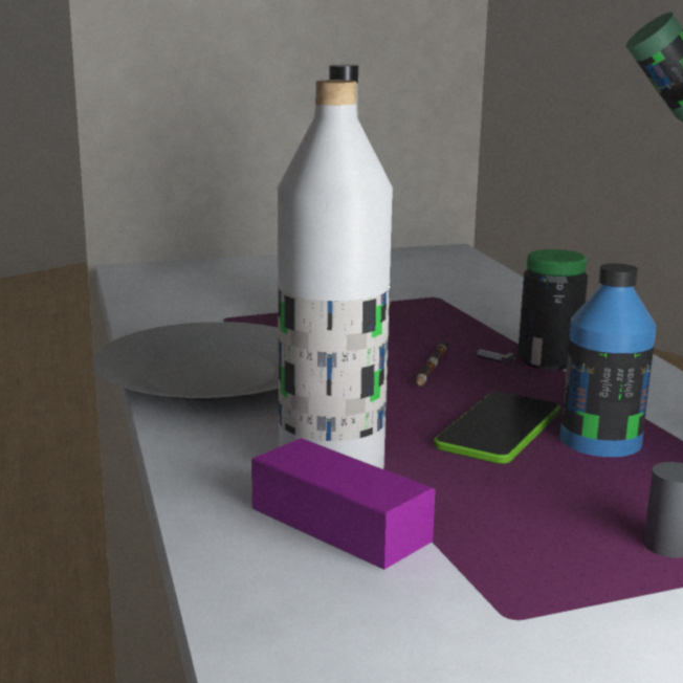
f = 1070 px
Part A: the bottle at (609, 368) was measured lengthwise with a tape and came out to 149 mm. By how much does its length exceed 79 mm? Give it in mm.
70 mm
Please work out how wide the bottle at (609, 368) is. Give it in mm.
about 62 mm
